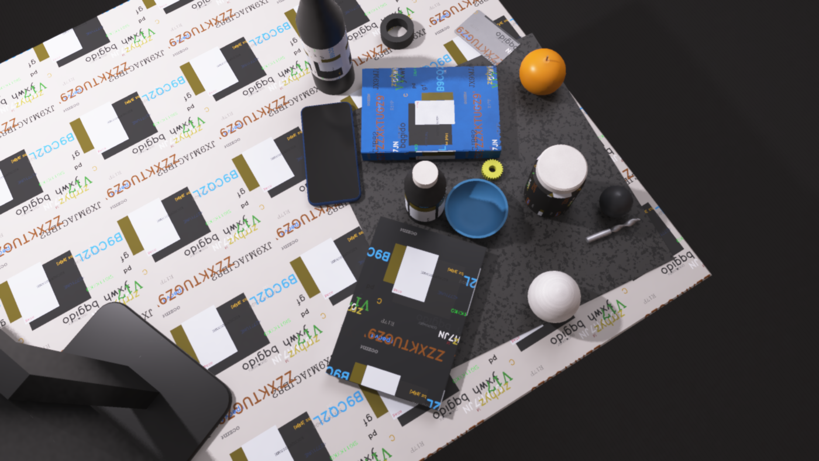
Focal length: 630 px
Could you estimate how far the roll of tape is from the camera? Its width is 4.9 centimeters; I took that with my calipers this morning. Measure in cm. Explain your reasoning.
Actual size ≈ 4.9 cm (your figure)
Edges: (380, 31), (413, 31)
Apparent size = 413 − 380 = 33 px
Depth = focal length × actual size ÷ apparent size = 630 × 4.9 ÷ 33 = 93.5 cm
